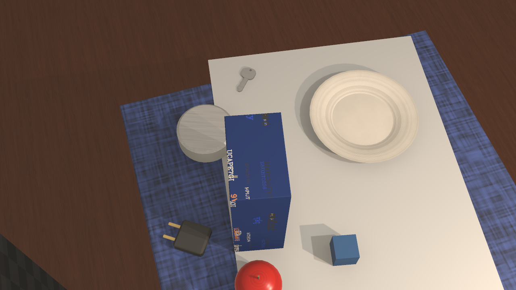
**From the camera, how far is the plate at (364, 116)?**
around 85.7cm

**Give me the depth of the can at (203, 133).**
around 80.5cm

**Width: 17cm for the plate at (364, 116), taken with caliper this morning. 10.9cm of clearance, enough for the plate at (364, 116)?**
no

